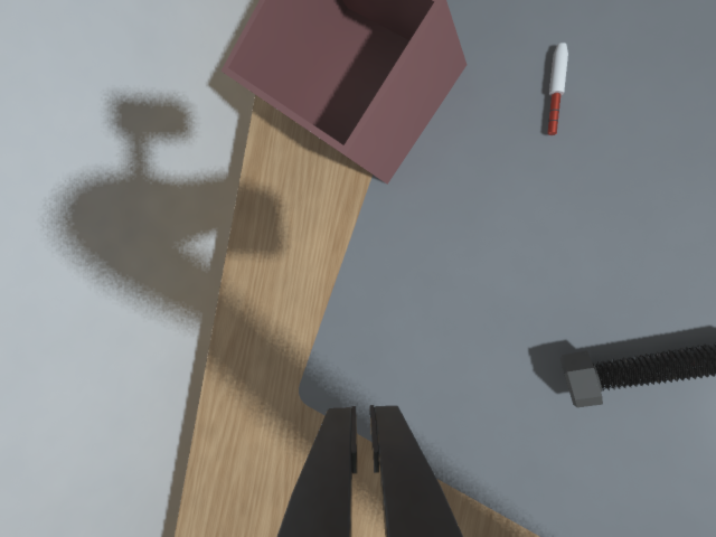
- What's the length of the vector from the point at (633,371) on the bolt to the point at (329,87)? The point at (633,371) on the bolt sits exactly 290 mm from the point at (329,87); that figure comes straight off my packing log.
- 290 mm
